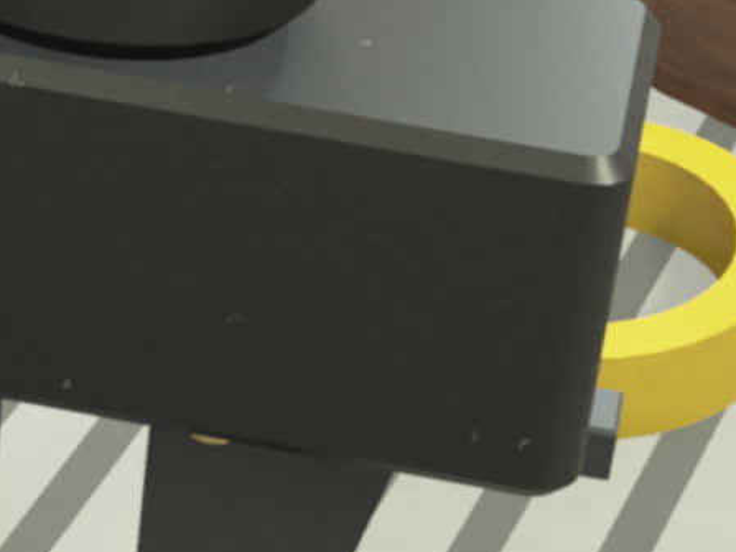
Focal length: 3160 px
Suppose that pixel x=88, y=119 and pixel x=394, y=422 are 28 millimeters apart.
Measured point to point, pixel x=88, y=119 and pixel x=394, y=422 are 28 millimeters apart.
